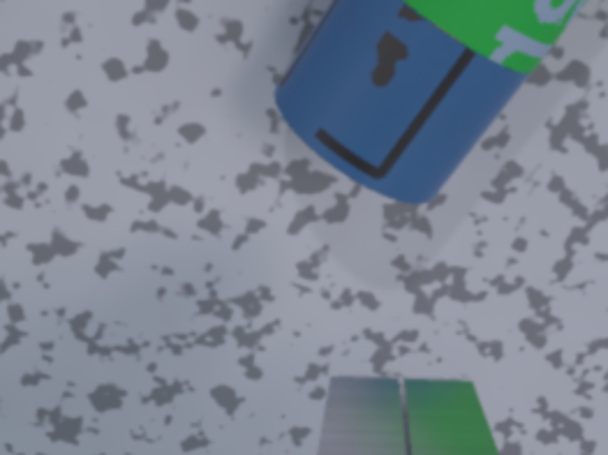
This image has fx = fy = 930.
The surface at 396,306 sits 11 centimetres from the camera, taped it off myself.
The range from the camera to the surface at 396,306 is 11 centimetres.
